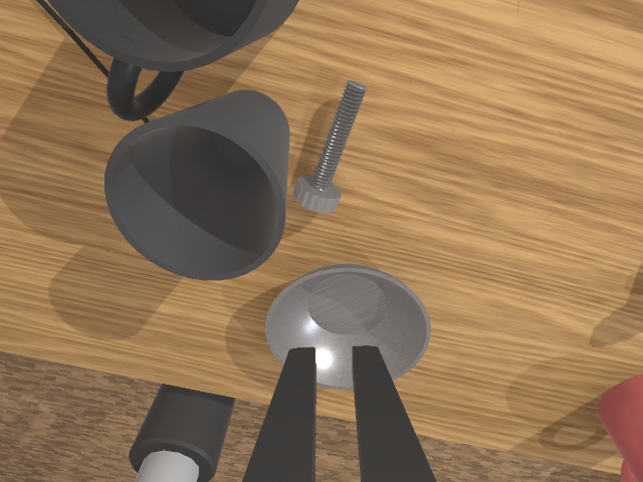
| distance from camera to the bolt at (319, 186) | 24.3cm |
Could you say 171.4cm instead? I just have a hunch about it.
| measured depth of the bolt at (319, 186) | 24.3cm |
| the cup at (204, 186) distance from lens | 22.1cm |
